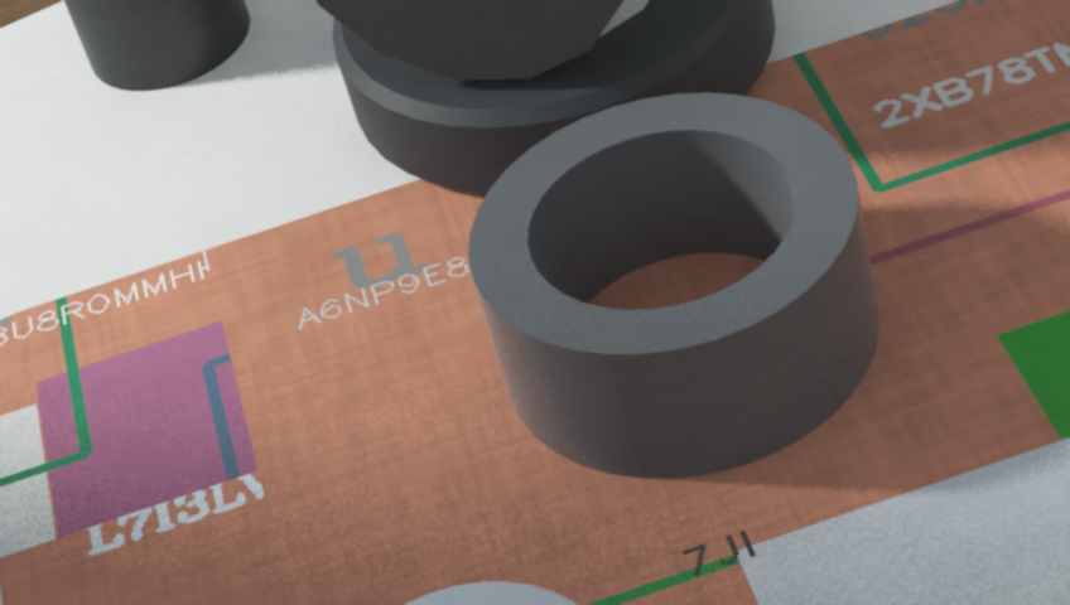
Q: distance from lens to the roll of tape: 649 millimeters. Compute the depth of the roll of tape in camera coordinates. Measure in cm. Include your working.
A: Distance from the camera ≈ 64.9 cm (as stated)
Answer: 64.9 cm
